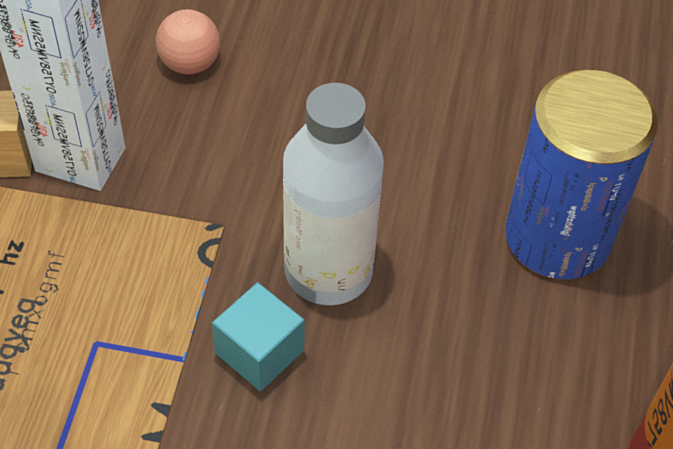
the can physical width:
2.5 inches.
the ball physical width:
1.6 inches.
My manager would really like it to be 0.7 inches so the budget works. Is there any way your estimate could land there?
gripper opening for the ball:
1.6 inches.
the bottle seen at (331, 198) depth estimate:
24.6 inches.
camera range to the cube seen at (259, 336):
25.8 inches.
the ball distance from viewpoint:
30.7 inches.
